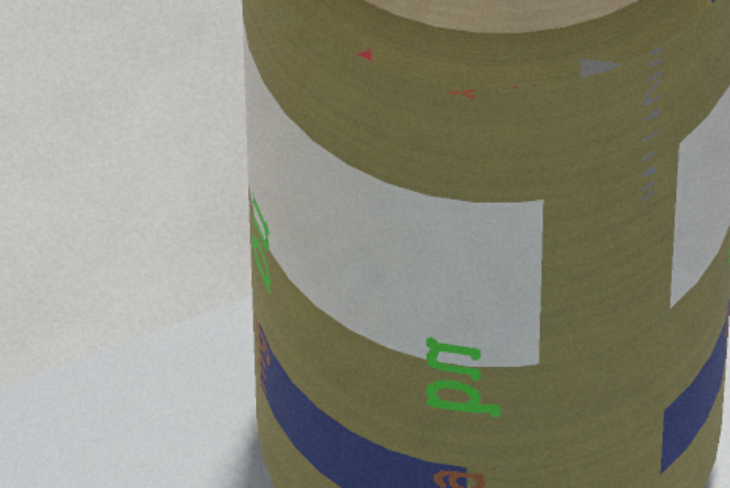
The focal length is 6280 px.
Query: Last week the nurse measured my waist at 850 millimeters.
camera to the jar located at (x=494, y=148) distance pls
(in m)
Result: Roughly 0.72 m
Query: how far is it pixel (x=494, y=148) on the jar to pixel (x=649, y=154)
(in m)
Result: Roughly 0.021 m
